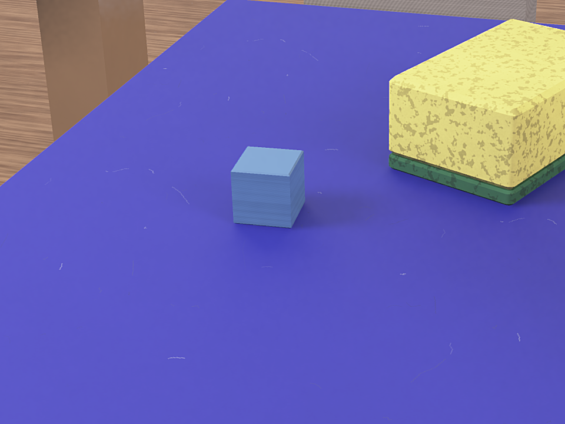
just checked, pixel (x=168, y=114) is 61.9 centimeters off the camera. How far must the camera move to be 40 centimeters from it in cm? 21.9 centimeters
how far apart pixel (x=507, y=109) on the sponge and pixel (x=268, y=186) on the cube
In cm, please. 10 centimeters
